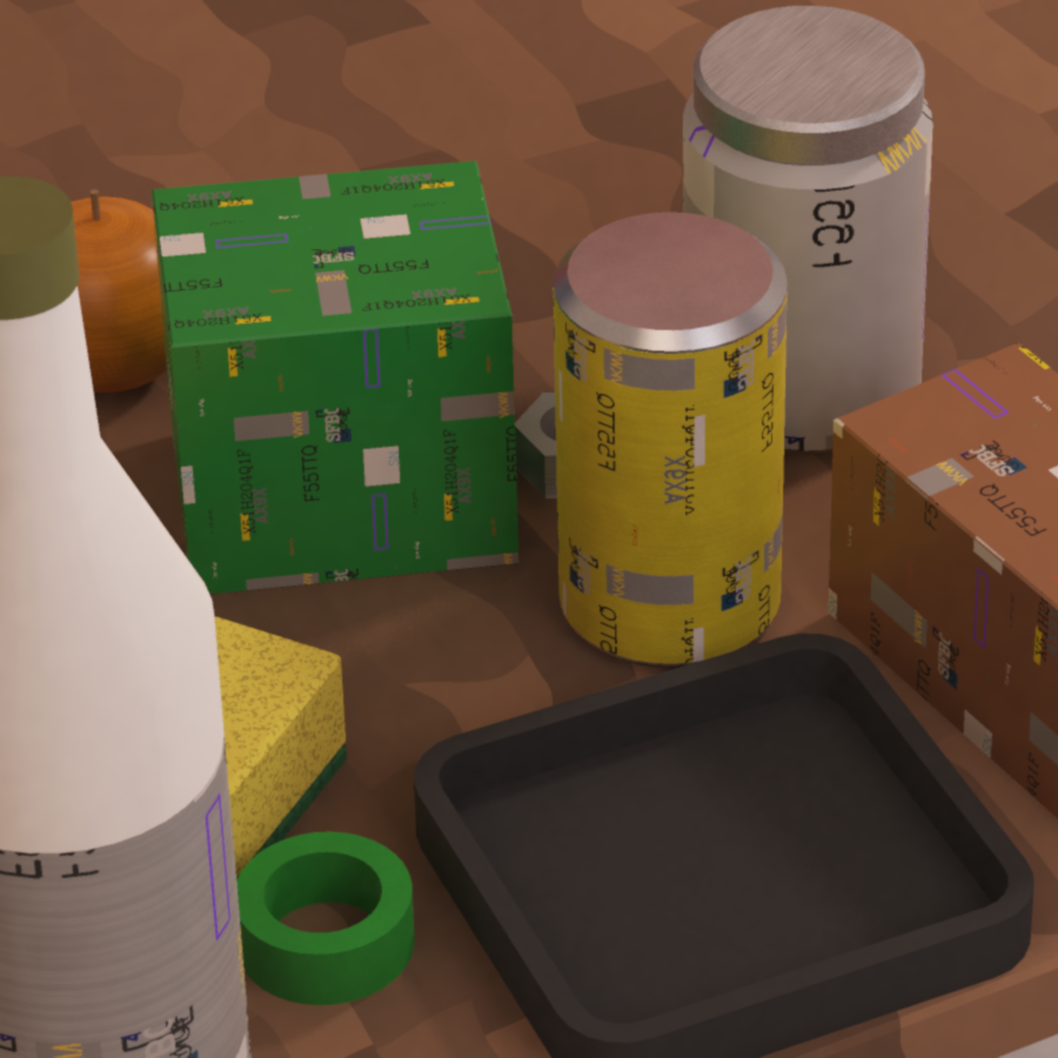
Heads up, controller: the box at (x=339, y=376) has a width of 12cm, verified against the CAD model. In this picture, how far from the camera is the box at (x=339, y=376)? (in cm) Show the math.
Real size = 12.0 cm (your figure)
Edges: (170, 392), (513, 362)
Size in pixels = √((513 - 170)² + (392 - 362)²) = 344 px
Focal length ≈ 4440 px
Depth = focal length · real size / size in pixels = 4440 · 12.0 / 344 = 154.9 cm
